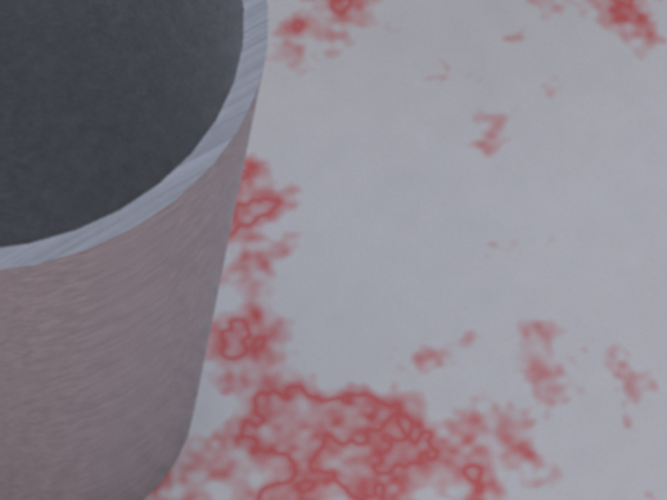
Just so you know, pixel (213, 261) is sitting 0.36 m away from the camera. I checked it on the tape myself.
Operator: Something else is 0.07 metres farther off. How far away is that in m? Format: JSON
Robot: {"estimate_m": 0.43}
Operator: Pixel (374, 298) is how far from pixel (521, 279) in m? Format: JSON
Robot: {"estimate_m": 0.023}
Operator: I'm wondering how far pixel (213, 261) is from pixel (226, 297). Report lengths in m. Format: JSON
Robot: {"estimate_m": 0.068}
